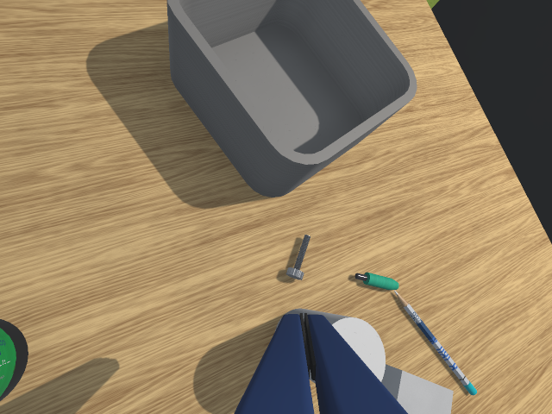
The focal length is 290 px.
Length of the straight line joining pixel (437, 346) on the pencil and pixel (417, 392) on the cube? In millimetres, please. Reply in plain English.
The 3D distance between pixel (437, 346) on the pencil and pixel (417, 392) on the cube comes to 80mm.

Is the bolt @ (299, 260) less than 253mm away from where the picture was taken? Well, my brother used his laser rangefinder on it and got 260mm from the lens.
no

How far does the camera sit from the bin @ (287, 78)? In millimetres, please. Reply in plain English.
Seen from the camera, the bin @ (287, 78) lies at a depth of 318mm.

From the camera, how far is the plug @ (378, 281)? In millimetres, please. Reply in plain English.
The distance from the camera to the plug @ (378, 281) is 277mm.

